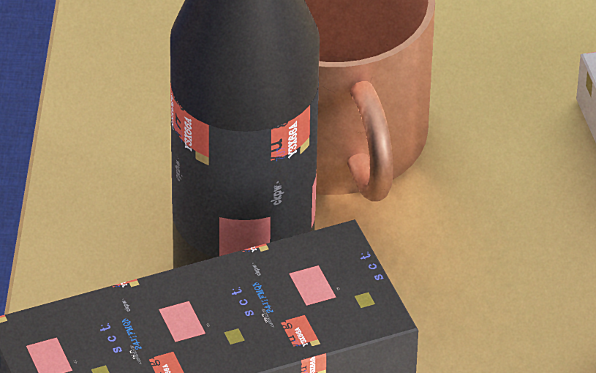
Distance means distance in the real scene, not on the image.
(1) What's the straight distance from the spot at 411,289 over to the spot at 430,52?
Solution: ~0.3ft.
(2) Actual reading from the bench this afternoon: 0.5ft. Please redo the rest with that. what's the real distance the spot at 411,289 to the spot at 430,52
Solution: 0.5ft.
